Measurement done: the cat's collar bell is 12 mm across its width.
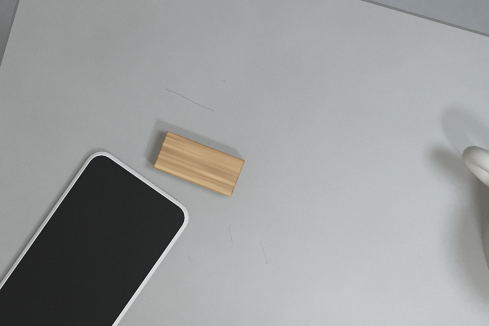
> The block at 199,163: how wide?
22 mm wide.
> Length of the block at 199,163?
It comes to about 46 mm.
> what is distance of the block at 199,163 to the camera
Approximately 708 mm.
